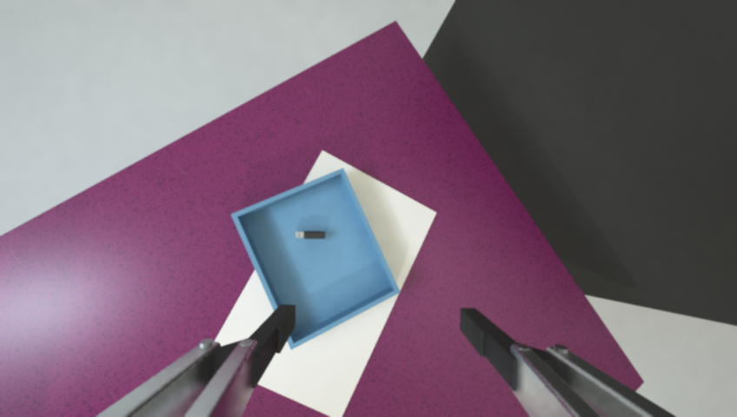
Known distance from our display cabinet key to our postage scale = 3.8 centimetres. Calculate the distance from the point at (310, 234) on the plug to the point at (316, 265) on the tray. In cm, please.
4.7 centimetres
